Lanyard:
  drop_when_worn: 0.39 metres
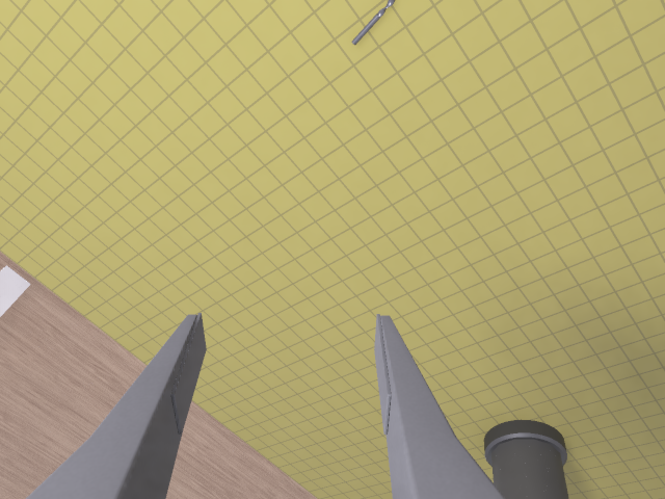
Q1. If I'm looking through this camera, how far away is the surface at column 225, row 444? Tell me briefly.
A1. 2.459 metres or so.

